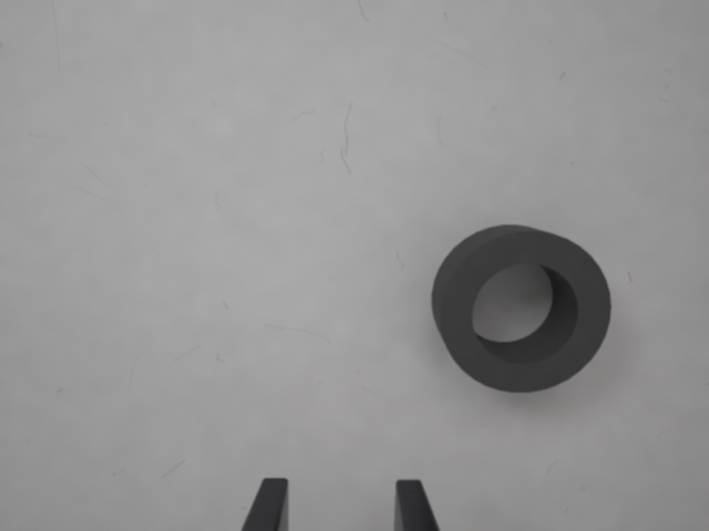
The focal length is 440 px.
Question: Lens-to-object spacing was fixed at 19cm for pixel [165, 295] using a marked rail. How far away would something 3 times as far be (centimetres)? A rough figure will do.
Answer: 57cm

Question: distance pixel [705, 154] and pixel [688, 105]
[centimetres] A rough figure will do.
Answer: 2cm

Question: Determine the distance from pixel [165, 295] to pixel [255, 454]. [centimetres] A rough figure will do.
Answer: 8cm

